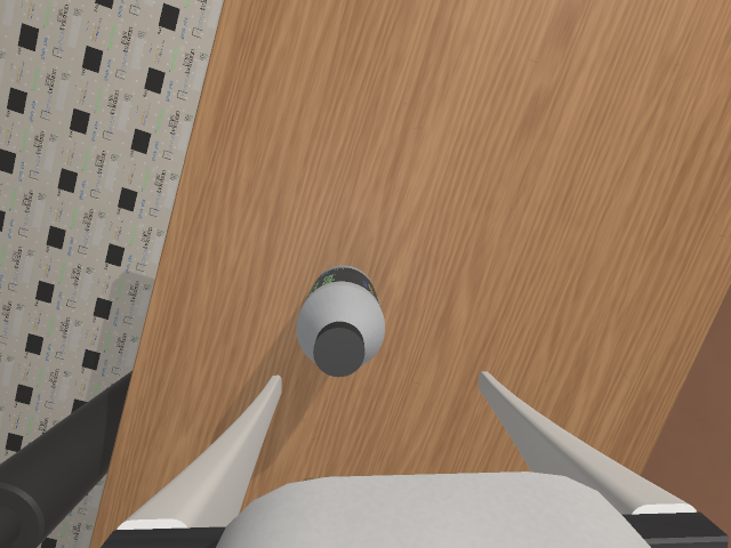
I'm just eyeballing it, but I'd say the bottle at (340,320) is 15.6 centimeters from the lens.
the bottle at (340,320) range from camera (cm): 23
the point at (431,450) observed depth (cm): 39.2
